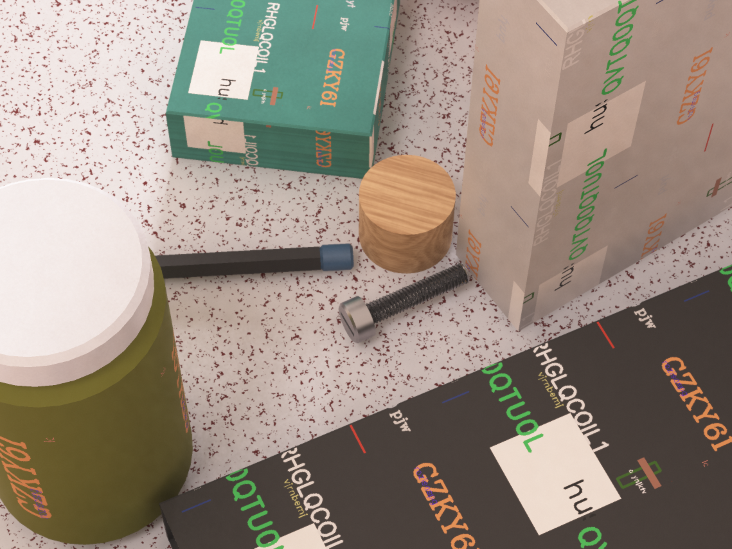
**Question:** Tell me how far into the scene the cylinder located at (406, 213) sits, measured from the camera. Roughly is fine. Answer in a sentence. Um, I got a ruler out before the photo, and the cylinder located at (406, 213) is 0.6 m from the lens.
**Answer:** The scene depth at the cylinder located at (406, 213) is 0.6 m.

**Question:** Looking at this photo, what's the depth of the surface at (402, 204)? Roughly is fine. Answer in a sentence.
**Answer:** The z-distance from the camera to the surface at (402, 204) is 0.6 m.

